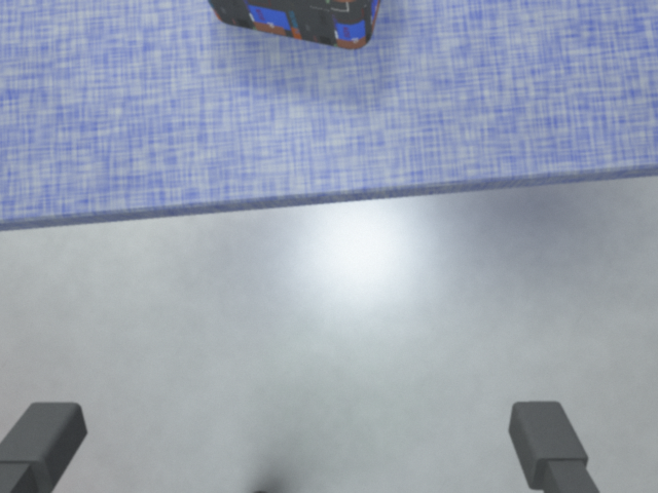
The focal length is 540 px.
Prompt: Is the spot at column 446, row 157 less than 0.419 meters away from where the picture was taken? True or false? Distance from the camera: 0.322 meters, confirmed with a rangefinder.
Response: true

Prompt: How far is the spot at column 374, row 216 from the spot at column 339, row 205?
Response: roughly 0.078 meters

